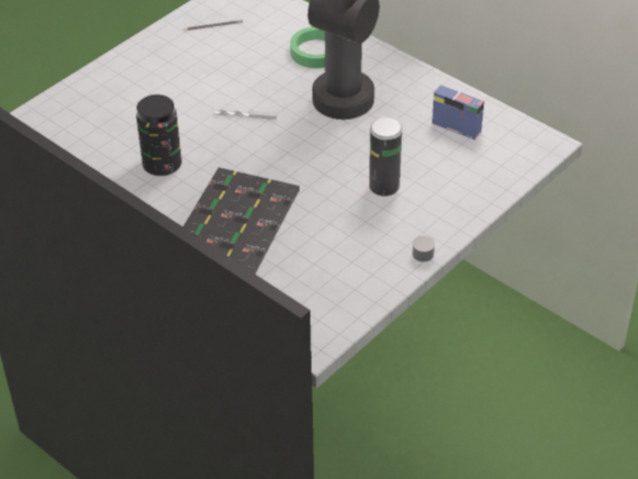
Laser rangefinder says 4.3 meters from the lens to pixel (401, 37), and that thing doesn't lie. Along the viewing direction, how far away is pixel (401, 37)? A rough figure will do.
Depth: 4.3 meters.
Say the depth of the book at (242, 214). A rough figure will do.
Depth: 3.2 meters.
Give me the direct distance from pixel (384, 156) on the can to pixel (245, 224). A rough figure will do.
It comes to 0.4 meters.
